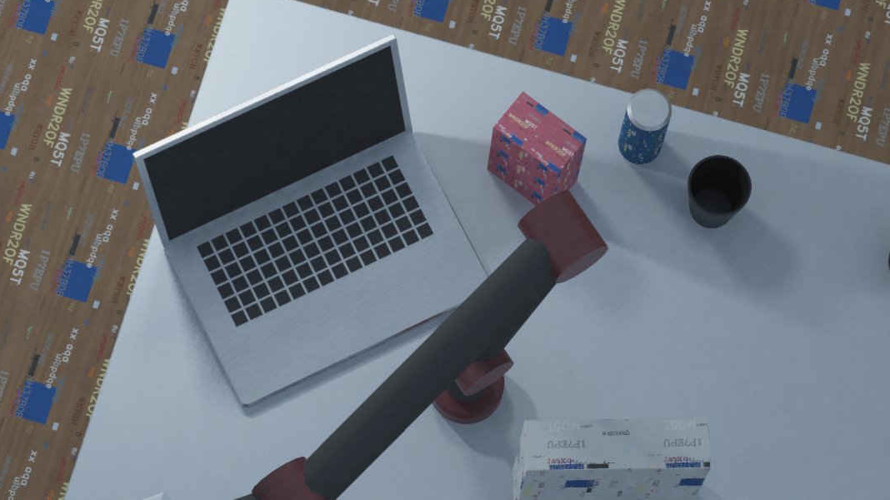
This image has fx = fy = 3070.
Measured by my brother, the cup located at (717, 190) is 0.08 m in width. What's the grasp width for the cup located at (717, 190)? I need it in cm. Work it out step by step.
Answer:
True size = 8.0 cm (as stated)
Answer: 8.0 cm
